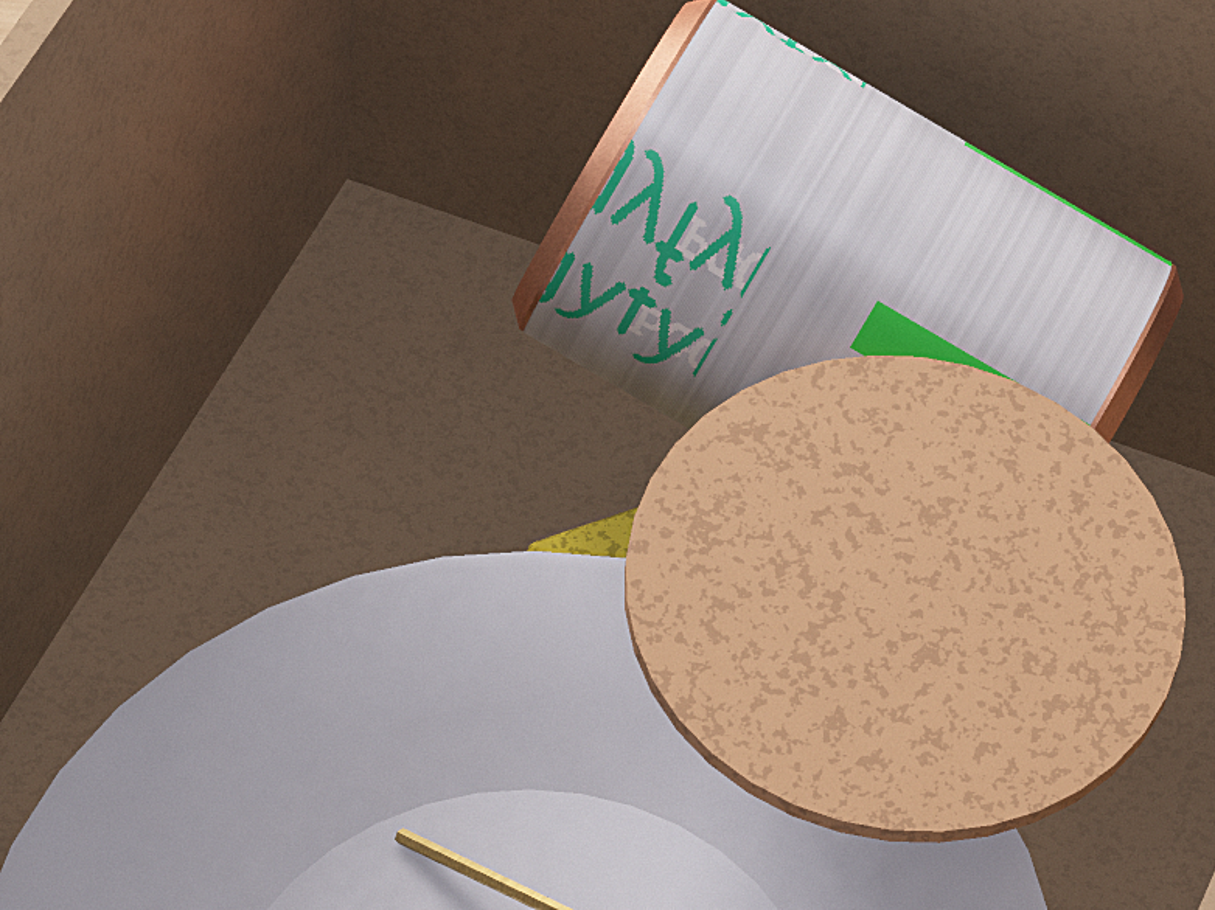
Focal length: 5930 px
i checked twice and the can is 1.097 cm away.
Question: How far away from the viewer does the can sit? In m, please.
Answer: It looks closer to 1.097 meters, so I'd double-check that 1.097 cm.

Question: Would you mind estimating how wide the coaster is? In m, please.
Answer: About 0.101 meters.

